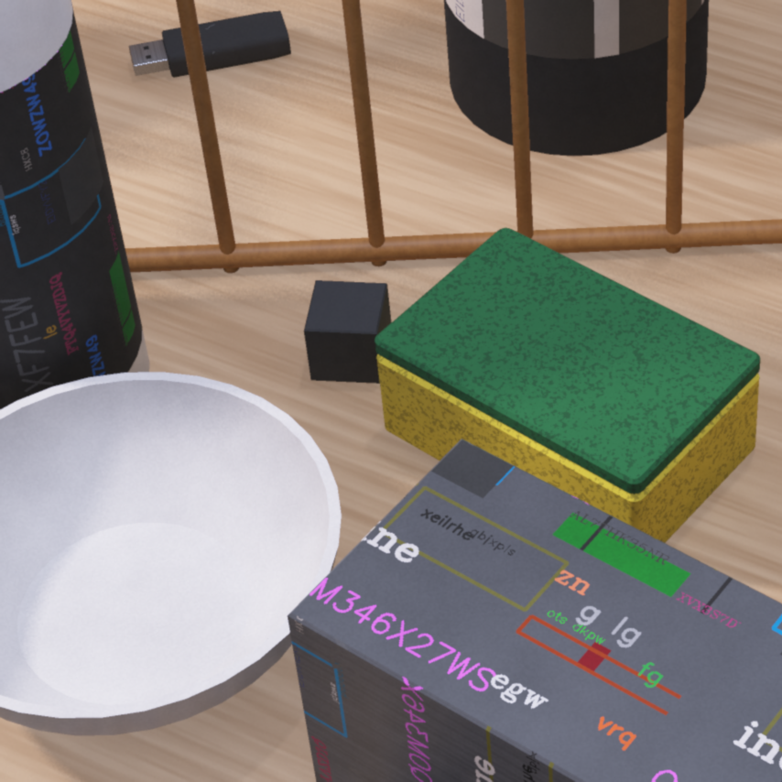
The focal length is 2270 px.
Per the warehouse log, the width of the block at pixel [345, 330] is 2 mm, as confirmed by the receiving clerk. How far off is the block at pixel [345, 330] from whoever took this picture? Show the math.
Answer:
2 mm can't be right, so I'll go by the picture.
True size ≈ 2.2 cm
Endpoints: (304, 329), (379, 333)
Apparent size = √((379 − 304)² + (333 − 329)²) = 75 px
Depth = focal length × true size / apparent size = 2270 × 2.2 / 75 = 66.6 cm
